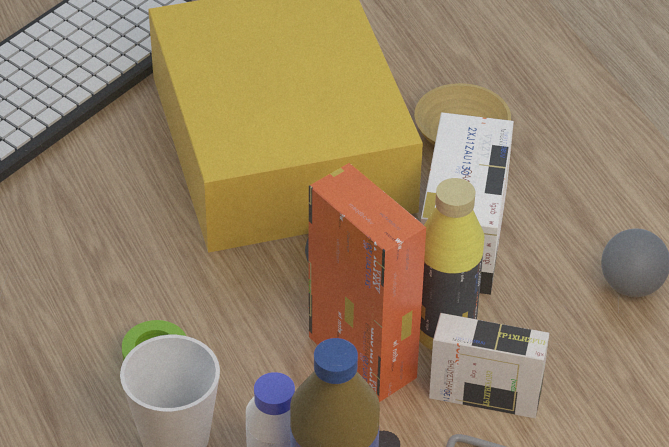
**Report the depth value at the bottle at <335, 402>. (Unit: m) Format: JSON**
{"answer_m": 1.32}

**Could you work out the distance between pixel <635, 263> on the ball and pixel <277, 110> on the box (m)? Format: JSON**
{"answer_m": 0.33}

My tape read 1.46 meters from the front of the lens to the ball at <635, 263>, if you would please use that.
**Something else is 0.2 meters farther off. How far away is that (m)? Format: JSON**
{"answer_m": 1.66}

